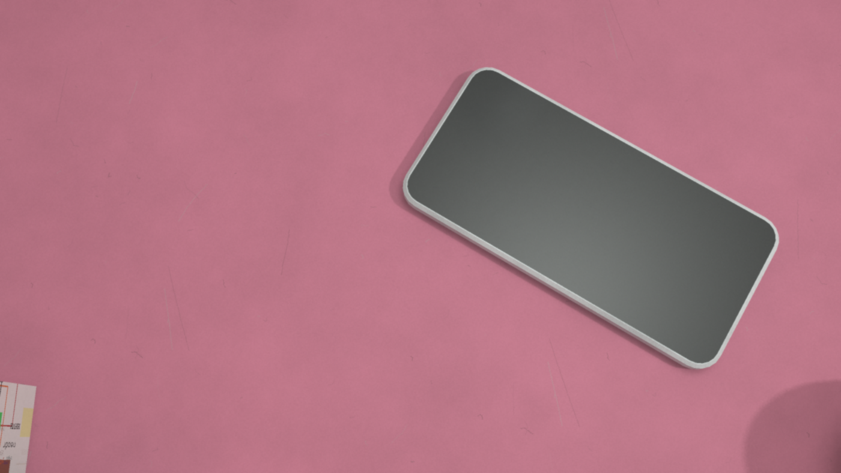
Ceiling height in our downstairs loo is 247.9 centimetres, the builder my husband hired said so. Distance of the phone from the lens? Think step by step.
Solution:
Actual span ≈ 7.5 cm
Endpoints: (550, 288), (632, 144)
Span in the image = √((632 − 550)² + (288 − 144)²) = 166 px
Focal length ≈ 870 px
Distance from the camera = focal length × actual span / span in the image = 870 × 7.5 / 166 = 39.3 cm
